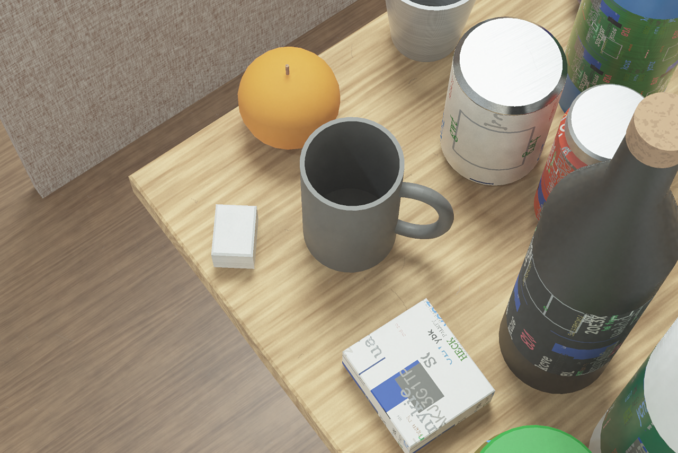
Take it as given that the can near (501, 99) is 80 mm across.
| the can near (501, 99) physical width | 80 mm |
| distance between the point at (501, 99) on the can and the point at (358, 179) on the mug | 143 mm |
